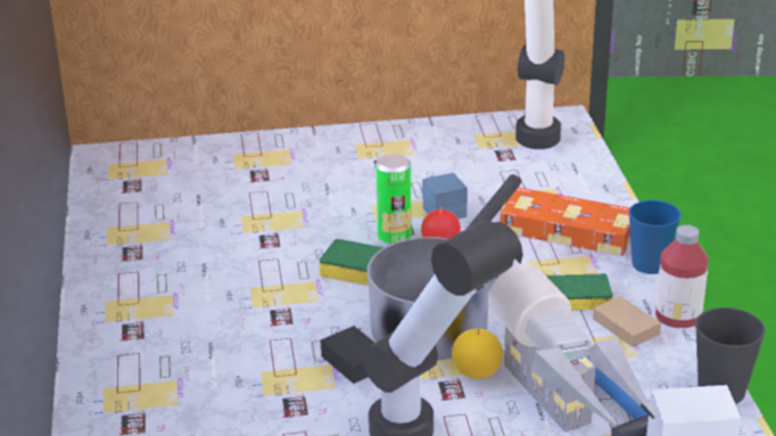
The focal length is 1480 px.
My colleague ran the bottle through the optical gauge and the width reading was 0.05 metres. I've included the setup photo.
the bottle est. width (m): 0.05
